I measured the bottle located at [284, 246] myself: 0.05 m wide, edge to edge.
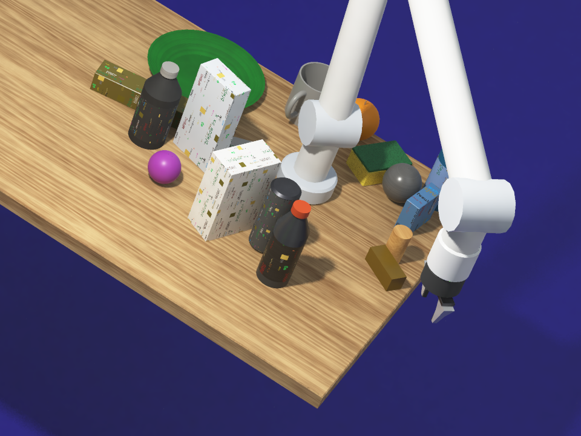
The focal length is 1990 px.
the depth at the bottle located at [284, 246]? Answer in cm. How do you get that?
Real span = 5.0 cm (from the question)
Edges: (270, 236), (302, 250)
Apparent span = sqrt((302 - 270)^2 + (250 - 236)^2) = 35 px
Depth = focal length * real span / apparent span = 1990 * 5.0 / 35 = 284.3 cm
